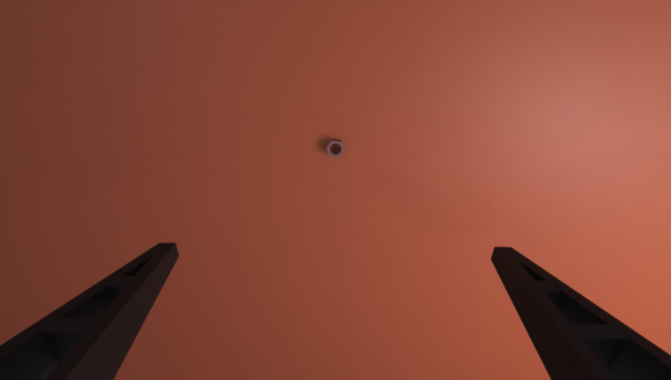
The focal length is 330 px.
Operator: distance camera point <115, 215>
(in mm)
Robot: Looks like 224 millimetres.
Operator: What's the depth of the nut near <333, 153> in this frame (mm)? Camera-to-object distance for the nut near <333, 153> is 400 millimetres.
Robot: 400 millimetres, going by the figure you gave.
